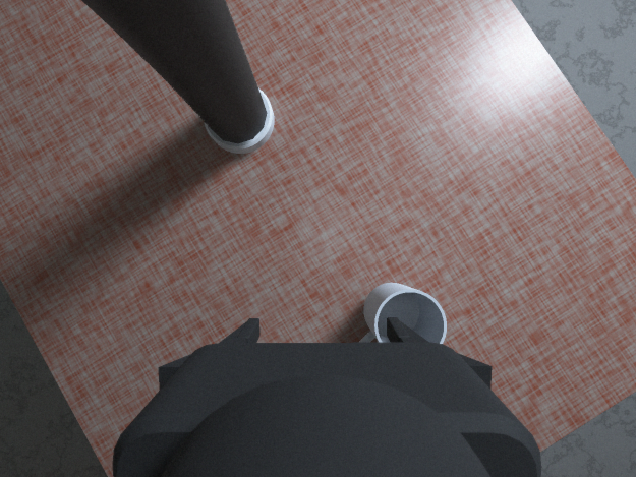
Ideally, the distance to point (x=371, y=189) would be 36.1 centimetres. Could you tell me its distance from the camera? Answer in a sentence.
The distance between the lens and point (x=371, y=189) is 42.2 centimetres.
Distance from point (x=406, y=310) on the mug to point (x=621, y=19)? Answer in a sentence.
As the crow flies, point (x=406, y=310) on the mug to point (x=621, y=19) is 146.1 centimetres.
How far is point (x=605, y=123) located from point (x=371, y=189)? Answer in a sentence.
A string stretched from point (x=605, y=123) to point (x=371, y=189) would measure 118.6 centimetres.
